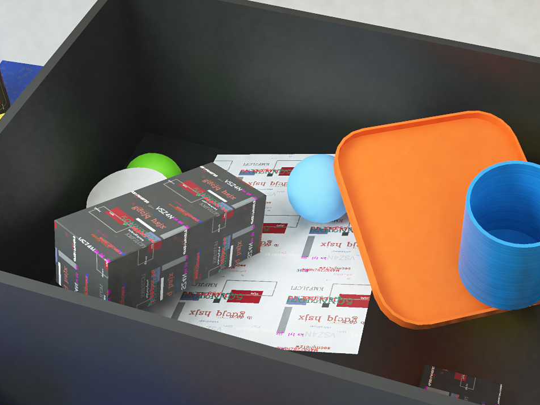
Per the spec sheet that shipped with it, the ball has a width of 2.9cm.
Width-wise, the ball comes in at 2.9cm.
